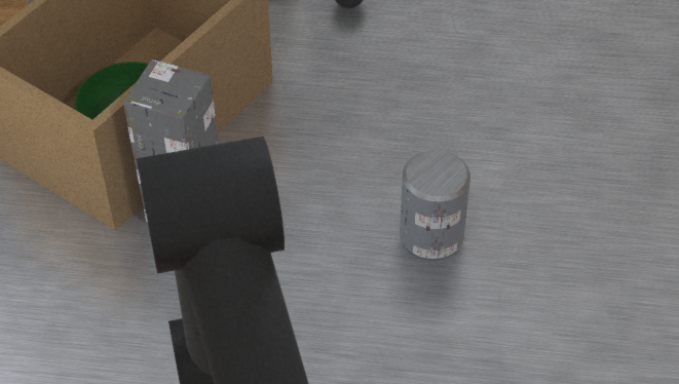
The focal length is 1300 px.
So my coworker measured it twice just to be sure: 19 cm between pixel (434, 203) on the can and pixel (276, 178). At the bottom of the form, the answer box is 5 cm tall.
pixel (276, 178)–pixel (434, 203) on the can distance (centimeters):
19
